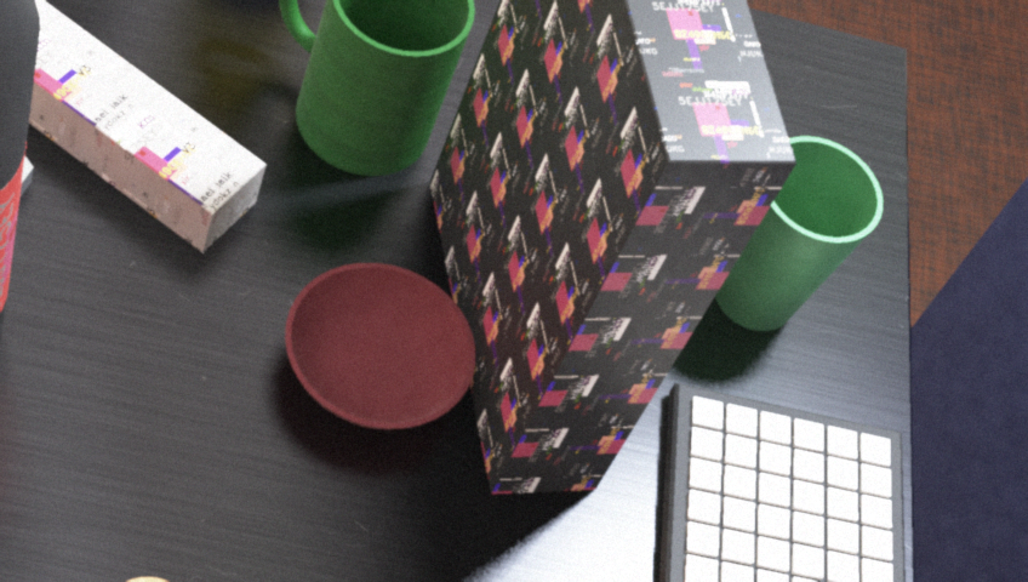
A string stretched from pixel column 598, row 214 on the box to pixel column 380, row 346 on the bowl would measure 8.6 inches.
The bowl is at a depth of 43.8 inches.
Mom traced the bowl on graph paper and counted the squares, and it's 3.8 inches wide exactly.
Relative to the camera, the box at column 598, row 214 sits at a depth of 36.4 inches.
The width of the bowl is 3.8 inches.
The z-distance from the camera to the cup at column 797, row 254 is 43.4 inches.
